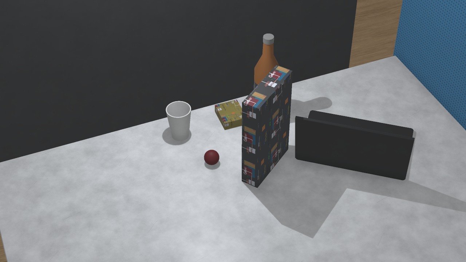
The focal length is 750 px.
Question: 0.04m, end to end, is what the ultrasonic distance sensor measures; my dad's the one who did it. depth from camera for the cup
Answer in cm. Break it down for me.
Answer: Physical size ≈ 11.6 cm
Edge pixels: (178, 101), (178, 141)
Apparent size = 141 - 101 = 40 px
Depth = focal length · physical size / apparent size = 750 · 11.6 / 40 = 217.5 cm
